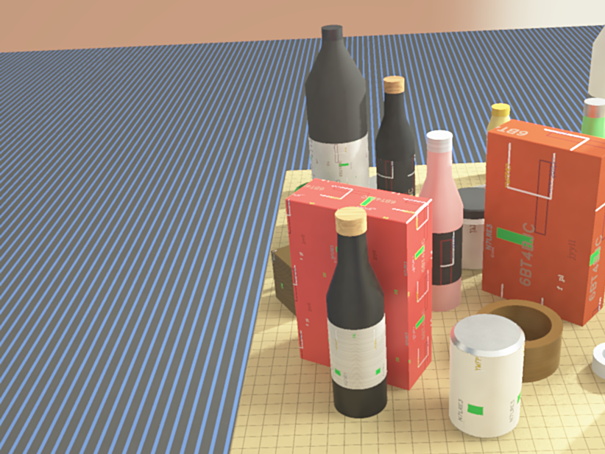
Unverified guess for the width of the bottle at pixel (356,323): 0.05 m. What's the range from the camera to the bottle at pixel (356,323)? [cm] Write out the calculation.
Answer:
True size ~ 5.9 cm
Edges: (326, 314), (384, 311)
Apparent size = sqrt((384 - 326)**2 + (314 - 311)**2) = 58 px
Focal length ~ 800 px
Distance = focal length * true size / apparent size = 800 * 5.9 / 58 = 81.4 cm
